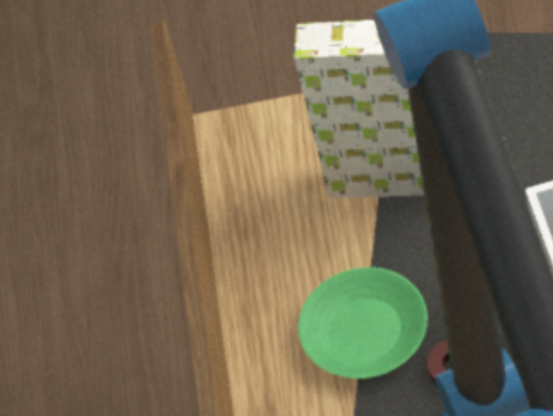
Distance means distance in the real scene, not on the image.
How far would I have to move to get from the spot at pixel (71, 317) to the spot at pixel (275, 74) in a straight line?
Approximately 0.6 m.
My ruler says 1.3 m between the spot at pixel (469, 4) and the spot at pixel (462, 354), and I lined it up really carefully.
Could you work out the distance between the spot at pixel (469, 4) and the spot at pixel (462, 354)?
I get 1.3 m.
